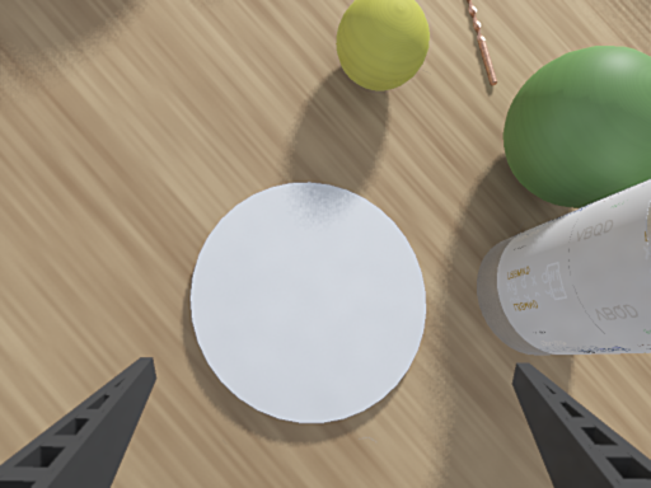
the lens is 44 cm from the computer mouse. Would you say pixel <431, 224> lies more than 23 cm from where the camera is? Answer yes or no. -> No.
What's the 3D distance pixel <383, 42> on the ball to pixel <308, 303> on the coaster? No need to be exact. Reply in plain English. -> They're about 11 cm apart.
